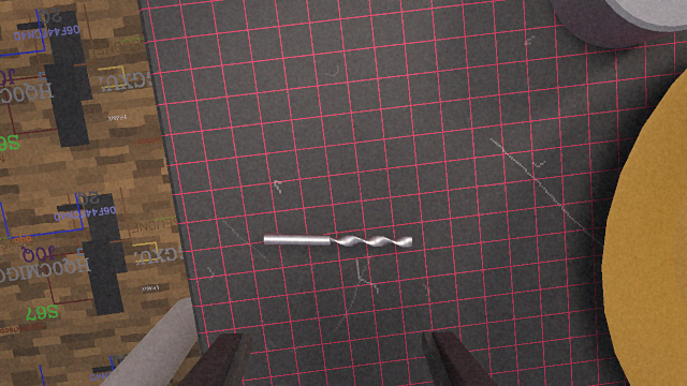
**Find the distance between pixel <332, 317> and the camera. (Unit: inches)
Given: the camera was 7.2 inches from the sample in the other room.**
approx. 6.5 inches

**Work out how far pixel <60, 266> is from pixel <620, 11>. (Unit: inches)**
approx. 44.8 inches

